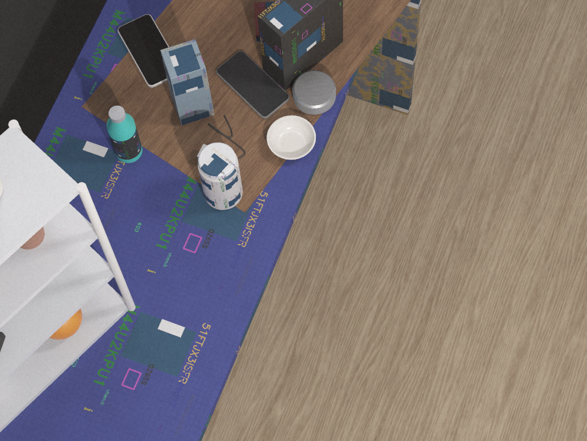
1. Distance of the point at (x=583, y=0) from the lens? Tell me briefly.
Somewhere near 3.88 m.
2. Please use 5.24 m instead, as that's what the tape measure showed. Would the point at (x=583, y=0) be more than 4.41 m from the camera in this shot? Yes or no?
yes
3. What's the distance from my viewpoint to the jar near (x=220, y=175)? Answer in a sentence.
That's 3.39 m.
